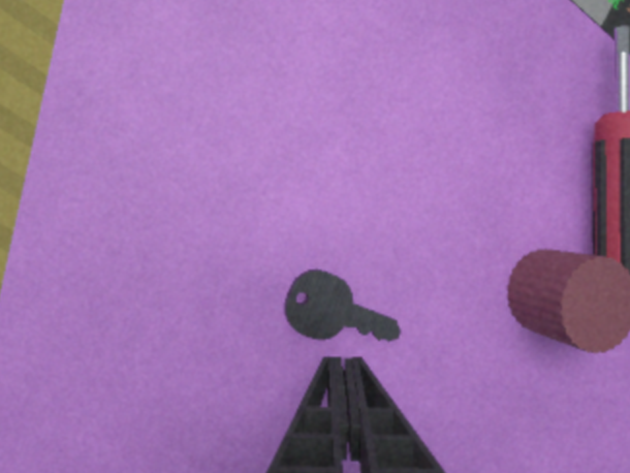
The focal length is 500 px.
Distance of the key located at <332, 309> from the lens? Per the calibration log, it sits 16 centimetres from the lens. 16 centimetres
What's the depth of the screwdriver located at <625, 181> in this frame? 17.2 centimetres
